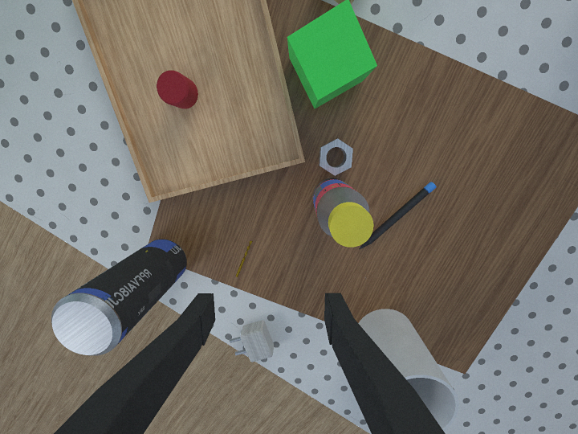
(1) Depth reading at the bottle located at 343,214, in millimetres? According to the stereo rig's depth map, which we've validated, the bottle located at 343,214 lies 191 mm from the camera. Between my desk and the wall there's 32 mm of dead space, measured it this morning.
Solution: 191 mm
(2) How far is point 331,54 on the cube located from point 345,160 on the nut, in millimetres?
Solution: about 97 mm
